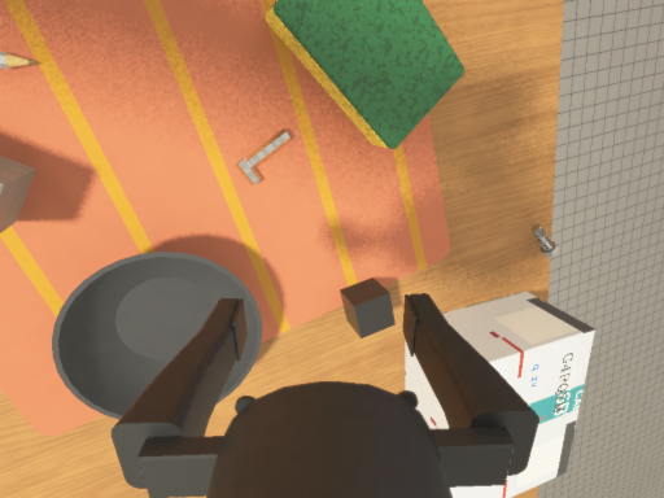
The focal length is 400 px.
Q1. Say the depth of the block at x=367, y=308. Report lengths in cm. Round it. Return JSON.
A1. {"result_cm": 28}

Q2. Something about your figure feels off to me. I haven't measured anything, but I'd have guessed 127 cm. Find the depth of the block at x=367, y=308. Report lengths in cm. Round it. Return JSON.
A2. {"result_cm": 28}

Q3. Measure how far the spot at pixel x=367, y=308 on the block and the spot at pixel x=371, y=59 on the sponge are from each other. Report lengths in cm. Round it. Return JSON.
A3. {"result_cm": 16}

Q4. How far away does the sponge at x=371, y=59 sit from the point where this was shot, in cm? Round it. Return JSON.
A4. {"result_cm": 22}

